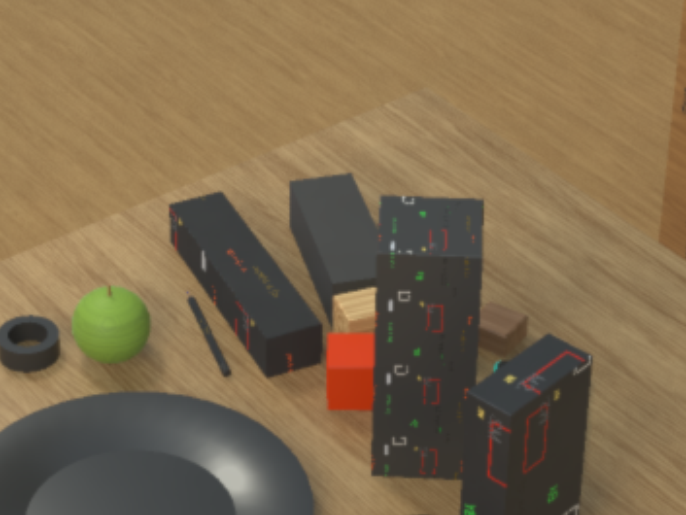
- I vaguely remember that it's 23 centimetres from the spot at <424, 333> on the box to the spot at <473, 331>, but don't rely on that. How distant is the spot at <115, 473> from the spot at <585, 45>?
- 223 centimetres
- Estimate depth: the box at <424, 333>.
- 182 centimetres
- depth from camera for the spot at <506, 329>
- 201 centimetres
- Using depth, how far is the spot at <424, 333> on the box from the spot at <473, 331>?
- 3 centimetres
